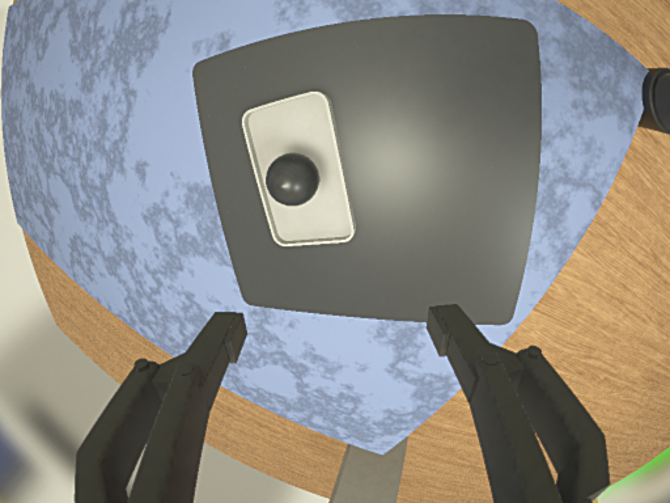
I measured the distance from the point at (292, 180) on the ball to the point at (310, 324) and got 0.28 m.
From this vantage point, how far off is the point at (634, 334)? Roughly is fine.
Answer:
The camera is 1.08 m from the point at (634, 334).
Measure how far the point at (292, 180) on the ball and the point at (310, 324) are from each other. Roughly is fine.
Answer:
According to the information above, 0.28 m.
